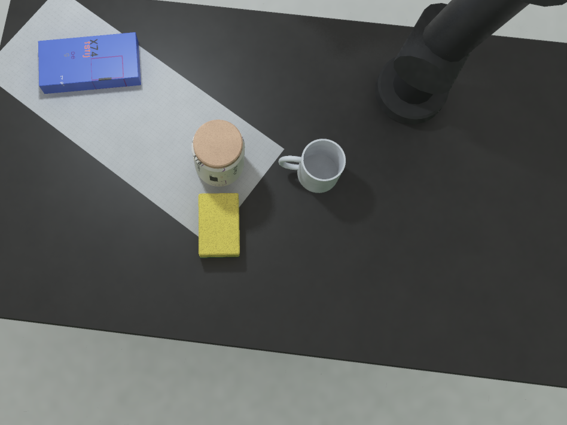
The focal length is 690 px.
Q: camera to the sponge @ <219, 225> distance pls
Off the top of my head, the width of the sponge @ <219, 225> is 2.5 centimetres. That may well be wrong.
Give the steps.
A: Physical size ≈ 6.8 cm
Endpoints: (198, 225), (238, 225)
Apparent size = 238 − 198 = 40 px
Distance from the camera = focal length × physical size ÷ apparent size = 690 × 6.8 ÷ 40 = 117.3 cm
